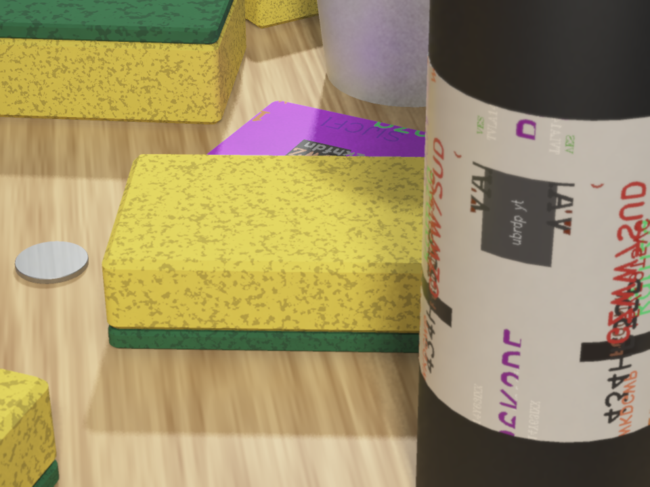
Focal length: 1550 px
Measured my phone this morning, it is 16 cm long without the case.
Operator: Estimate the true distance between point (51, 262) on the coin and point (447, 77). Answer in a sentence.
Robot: Going straight from point (51, 262) on the coin to point (447, 77) covers 19.7 cm.
